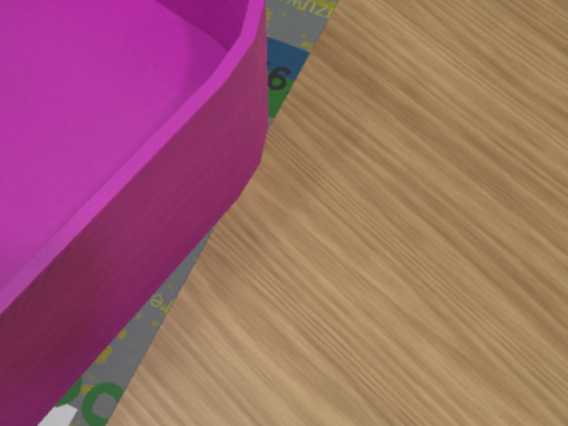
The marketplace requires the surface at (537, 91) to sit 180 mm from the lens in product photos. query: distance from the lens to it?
243 mm
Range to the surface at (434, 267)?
215 mm
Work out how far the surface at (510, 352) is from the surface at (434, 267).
33 mm
